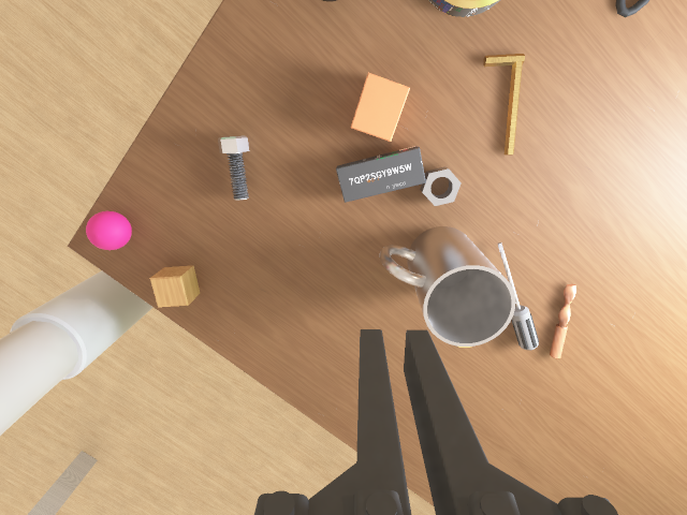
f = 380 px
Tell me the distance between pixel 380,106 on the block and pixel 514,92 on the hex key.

about 12.4cm

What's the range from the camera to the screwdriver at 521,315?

about 40.2cm

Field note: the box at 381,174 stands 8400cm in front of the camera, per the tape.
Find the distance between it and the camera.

That 8400cm doesn't fit this picture. I'd estimate 35.4cm.

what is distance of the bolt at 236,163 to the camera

about 36.4cm

